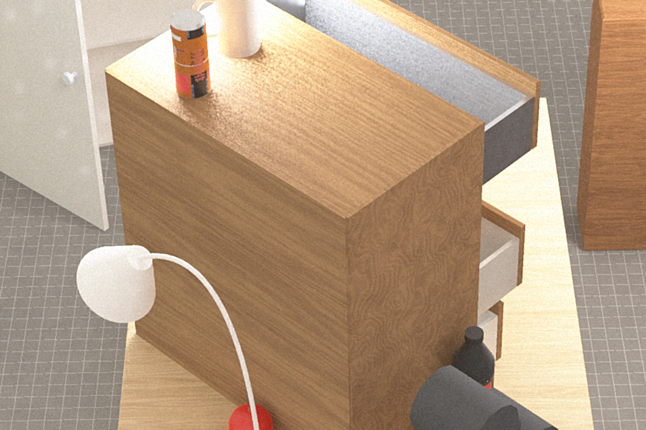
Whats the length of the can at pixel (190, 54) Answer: 14cm.
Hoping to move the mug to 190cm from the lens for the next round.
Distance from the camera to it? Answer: 305cm.
